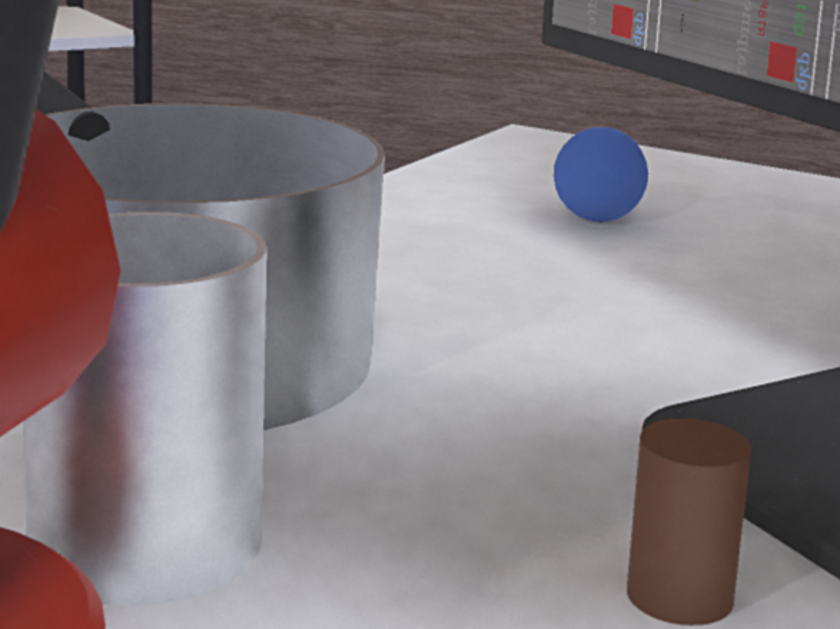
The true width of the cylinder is 33 millimetres.
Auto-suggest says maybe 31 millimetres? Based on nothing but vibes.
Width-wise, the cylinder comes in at 33 millimetres.
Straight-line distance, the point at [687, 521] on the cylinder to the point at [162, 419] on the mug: 160 millimetres.
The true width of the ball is 54 millimetres.
